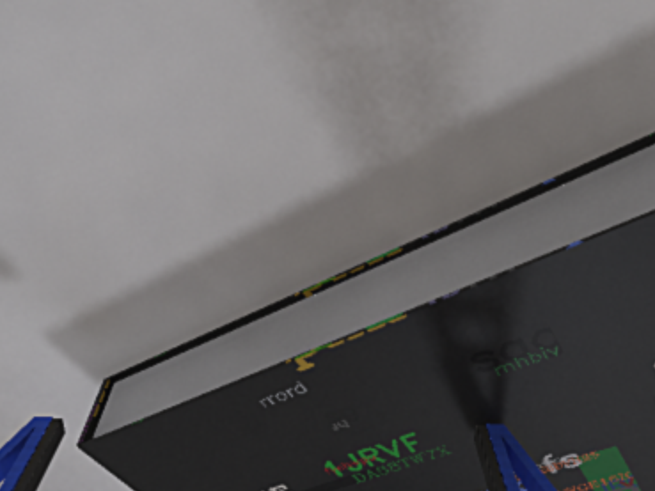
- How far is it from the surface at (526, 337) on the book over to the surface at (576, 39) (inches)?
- 2.3 inches
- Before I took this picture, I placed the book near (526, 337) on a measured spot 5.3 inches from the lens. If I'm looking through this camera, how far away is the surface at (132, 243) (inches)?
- 6.1 inches
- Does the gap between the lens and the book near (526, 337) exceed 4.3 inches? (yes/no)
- yes
